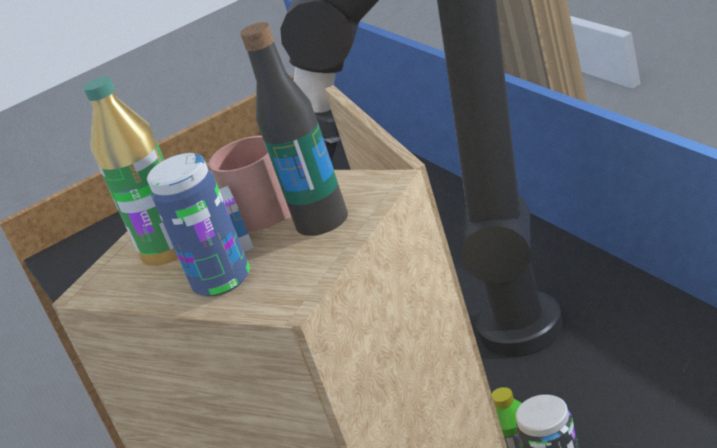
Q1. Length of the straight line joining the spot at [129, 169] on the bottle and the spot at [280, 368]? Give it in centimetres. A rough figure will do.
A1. approx. 27 cm

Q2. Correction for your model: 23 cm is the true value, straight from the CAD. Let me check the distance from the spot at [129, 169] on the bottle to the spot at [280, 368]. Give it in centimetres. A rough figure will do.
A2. 23 cm

